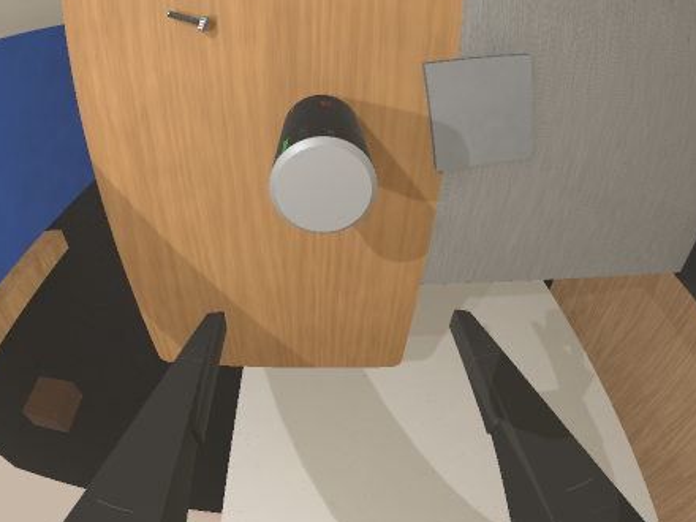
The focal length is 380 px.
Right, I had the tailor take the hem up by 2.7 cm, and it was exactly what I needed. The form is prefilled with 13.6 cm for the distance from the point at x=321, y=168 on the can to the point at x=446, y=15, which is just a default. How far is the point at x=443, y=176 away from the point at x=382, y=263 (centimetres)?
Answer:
Around 11.7 cm.
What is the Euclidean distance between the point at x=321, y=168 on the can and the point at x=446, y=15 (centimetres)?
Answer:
Around 18.6 cm.
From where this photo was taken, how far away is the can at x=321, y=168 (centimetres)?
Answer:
Around 21.6 cm.
